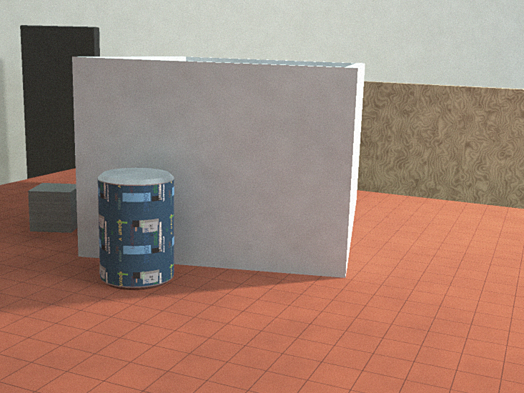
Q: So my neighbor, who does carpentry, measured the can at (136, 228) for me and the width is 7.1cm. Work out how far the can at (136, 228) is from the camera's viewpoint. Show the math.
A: True span ~ 7.1 cm (as stated)
Edges: (99, 229), (173, 229)
Span in pixels = 173 - 99 = 74 px
Focal length ~ 660 px
Distance = focal length * true span / span in pixels = 660 * 7.1 / 74 = 63.3 cm
